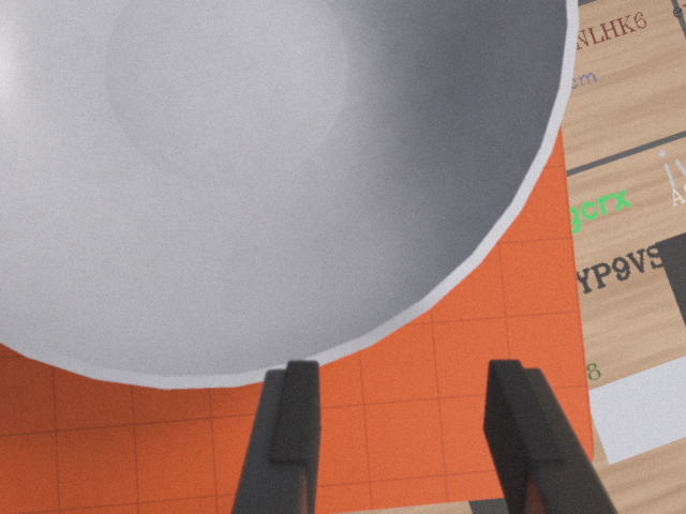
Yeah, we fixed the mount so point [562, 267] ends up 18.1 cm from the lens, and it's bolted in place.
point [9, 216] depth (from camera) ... 15.8 cm.
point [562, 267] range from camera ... 18.1 cm.
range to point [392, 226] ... 16.3 cm.
